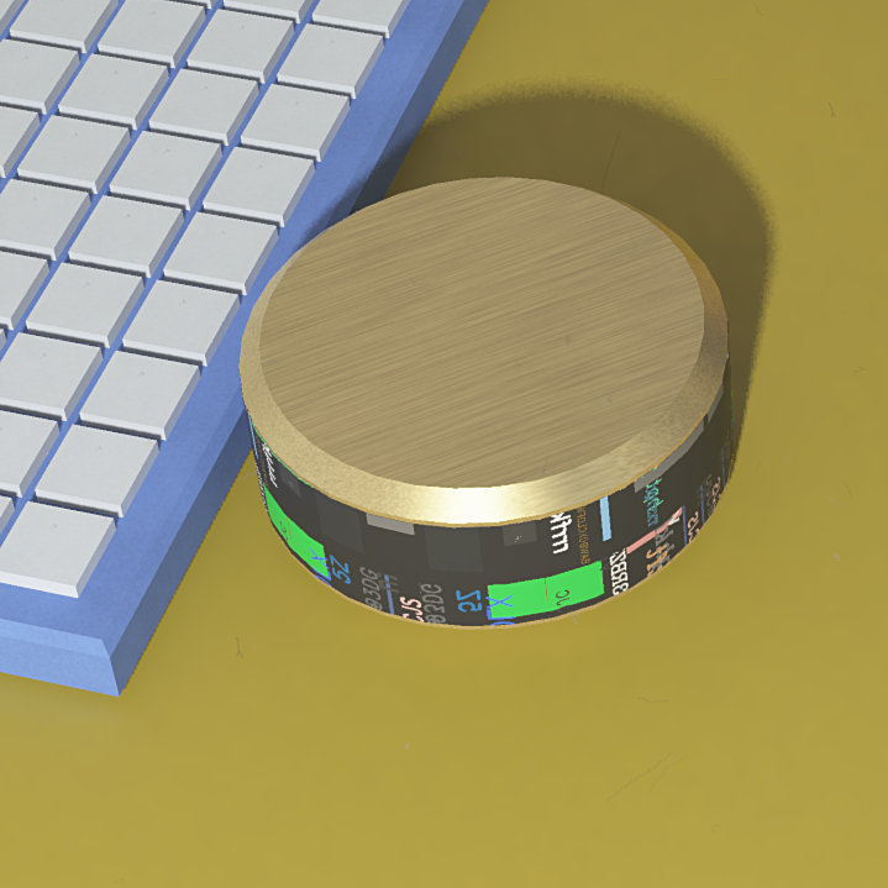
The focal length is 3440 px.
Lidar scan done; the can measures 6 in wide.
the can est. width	6 in.
